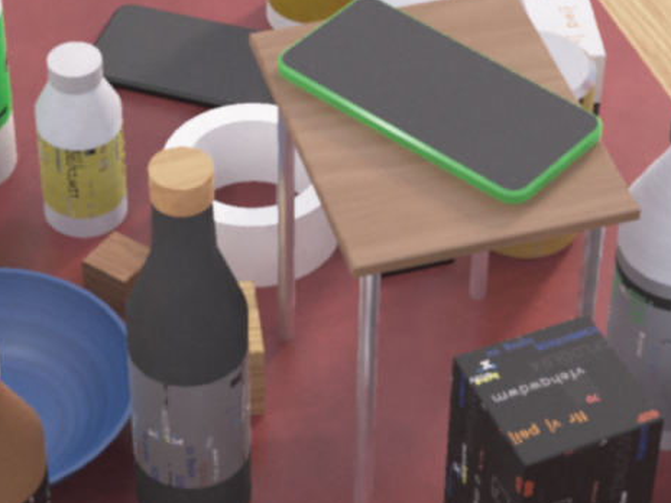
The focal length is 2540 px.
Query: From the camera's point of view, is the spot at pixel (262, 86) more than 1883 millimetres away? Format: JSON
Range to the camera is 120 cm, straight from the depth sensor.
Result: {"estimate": false}
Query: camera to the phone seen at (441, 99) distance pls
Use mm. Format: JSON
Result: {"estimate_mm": 952}
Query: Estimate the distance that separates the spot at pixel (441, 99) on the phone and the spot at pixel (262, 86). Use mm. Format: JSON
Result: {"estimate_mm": 260}
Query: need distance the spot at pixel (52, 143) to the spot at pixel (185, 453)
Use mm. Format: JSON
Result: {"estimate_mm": 188}
